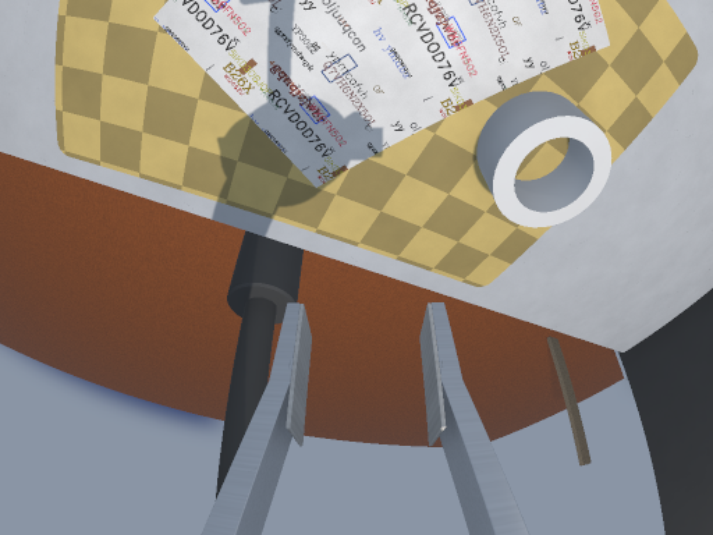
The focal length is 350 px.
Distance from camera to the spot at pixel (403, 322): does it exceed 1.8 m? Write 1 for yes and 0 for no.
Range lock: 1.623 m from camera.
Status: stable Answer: 0
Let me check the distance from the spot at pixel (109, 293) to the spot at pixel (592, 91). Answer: roughly 1.901 m
